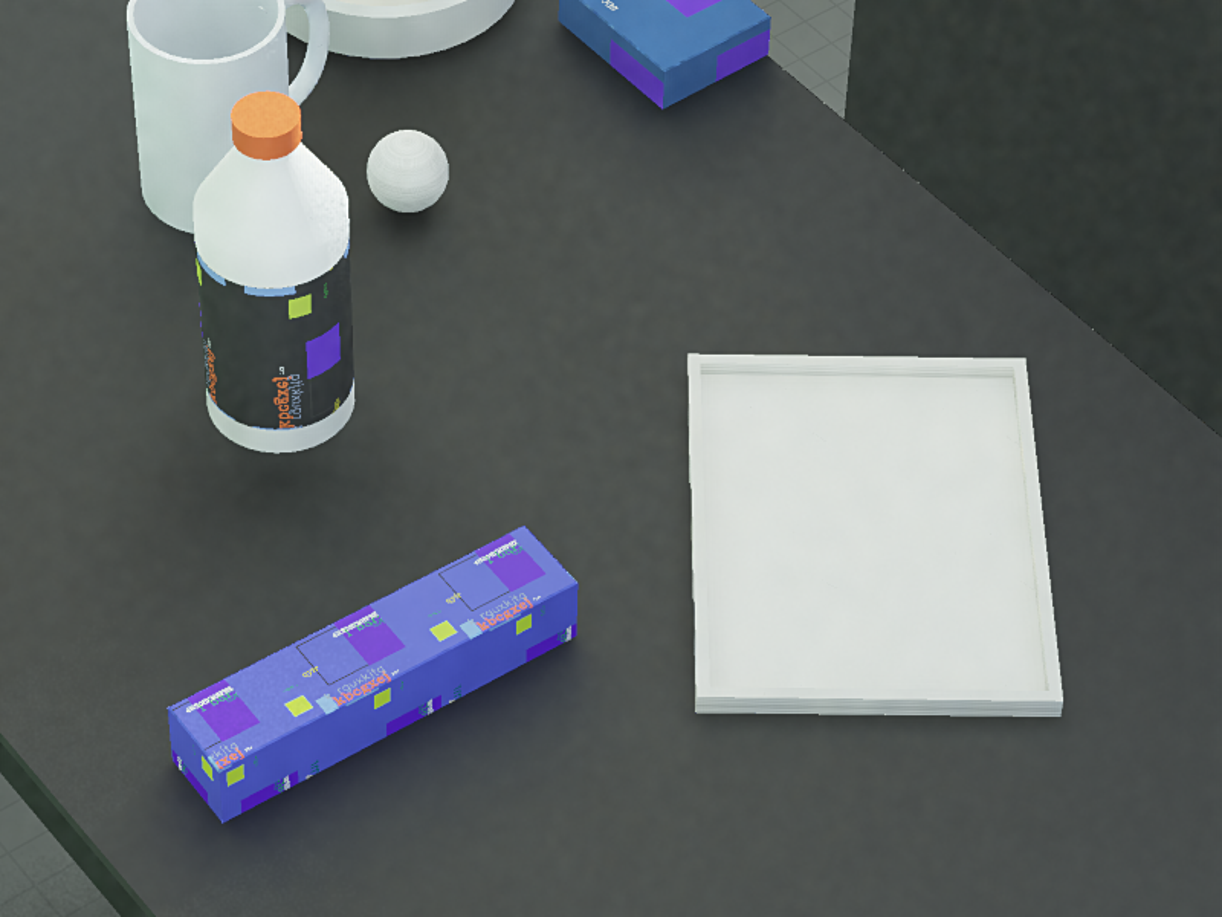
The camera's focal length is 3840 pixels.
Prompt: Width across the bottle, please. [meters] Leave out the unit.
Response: 0.07

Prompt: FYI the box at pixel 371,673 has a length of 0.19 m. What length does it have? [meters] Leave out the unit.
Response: 0.19

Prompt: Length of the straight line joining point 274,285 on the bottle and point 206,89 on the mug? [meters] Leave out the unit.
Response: 0.15

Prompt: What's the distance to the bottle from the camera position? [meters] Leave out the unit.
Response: 1.71

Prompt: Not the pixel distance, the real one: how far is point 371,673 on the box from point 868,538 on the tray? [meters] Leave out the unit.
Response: 0.25

